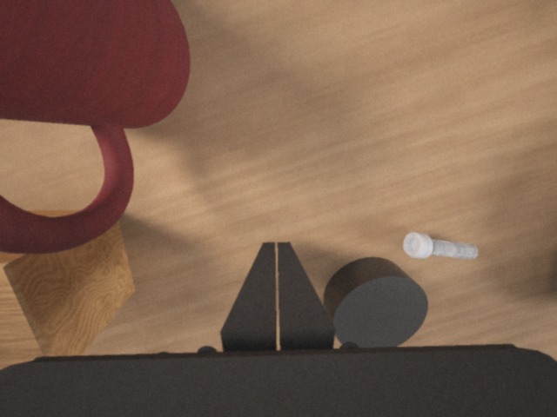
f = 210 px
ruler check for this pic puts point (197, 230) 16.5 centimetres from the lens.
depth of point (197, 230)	16.5 centimetres
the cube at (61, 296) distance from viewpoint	11 centimetres
